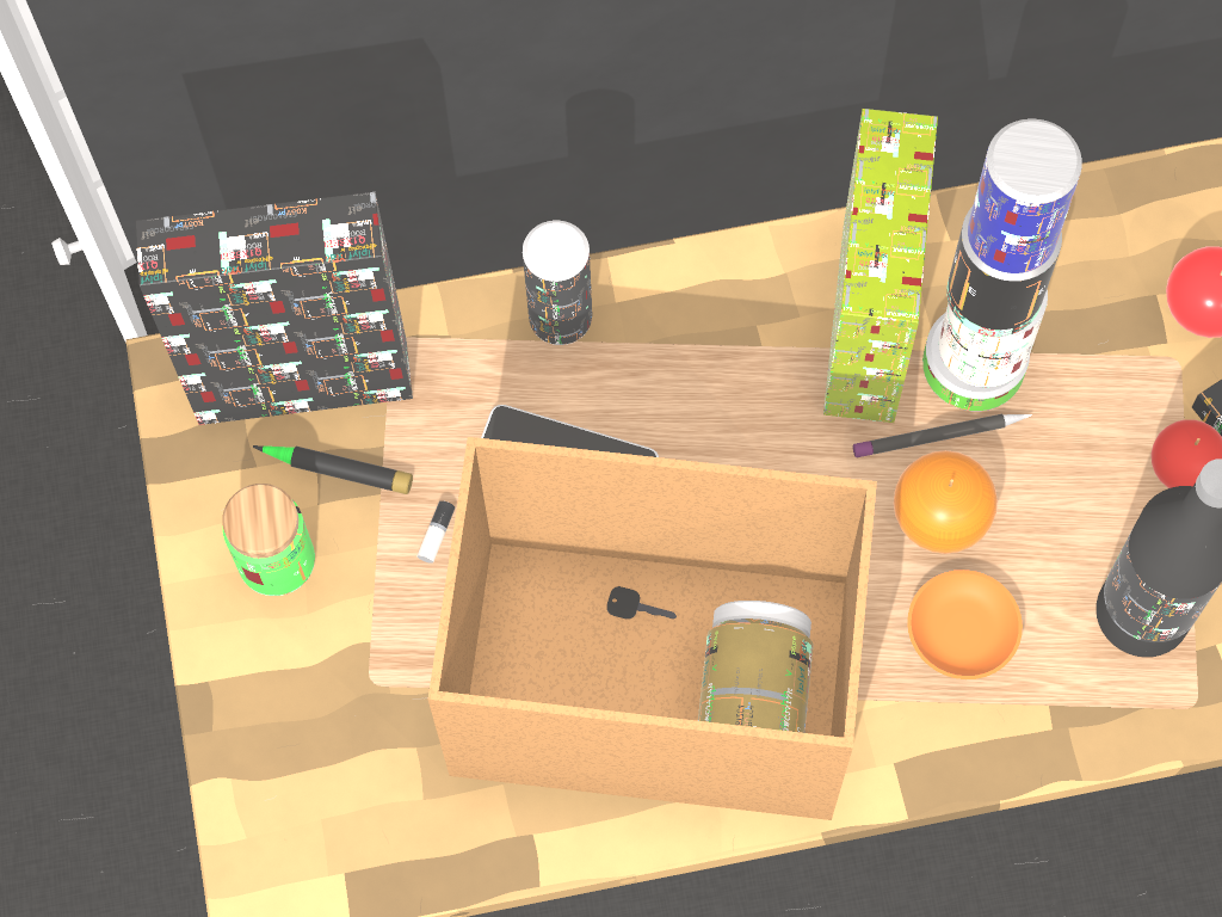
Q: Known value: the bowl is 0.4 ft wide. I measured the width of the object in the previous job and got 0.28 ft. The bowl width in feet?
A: 0.4 ft
